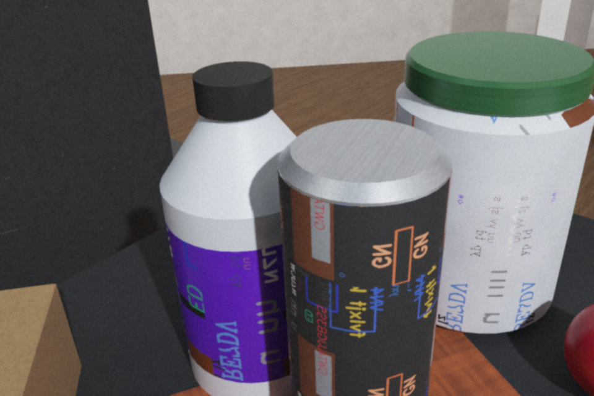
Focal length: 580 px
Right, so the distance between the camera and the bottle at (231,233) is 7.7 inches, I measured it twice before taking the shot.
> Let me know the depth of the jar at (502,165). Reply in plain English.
The distance from the camera to the jar at (502,165) is 8.7 inches.
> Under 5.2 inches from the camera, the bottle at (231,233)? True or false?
False
